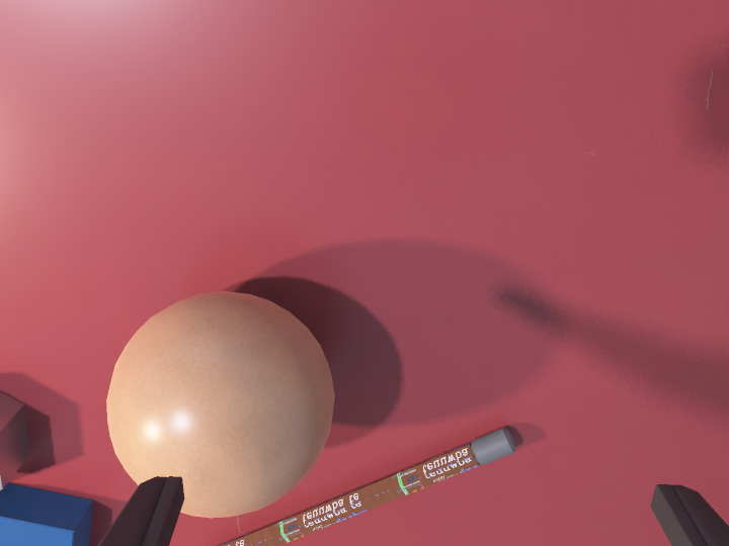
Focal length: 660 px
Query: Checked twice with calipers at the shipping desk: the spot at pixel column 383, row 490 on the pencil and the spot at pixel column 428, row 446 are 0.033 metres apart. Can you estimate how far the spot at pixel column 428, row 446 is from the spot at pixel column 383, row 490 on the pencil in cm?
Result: 3.3
